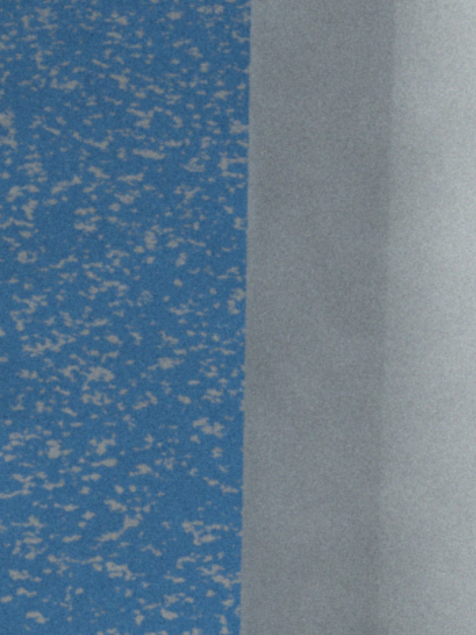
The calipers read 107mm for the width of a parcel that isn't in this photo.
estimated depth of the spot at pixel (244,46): 1698mm
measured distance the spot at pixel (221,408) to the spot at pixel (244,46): 279mm
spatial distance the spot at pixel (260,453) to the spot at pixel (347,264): 60mm
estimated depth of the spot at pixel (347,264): 914mm
